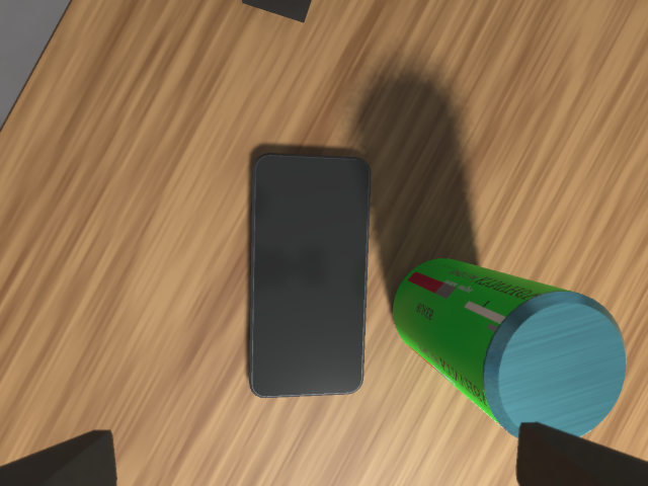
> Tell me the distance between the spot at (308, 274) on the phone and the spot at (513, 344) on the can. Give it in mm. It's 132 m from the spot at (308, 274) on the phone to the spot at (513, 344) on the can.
About 132 millimeters, going by the photo. Is 132 m a typo?
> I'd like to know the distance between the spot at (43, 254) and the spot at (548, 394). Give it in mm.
Approximately 268 millimeters.
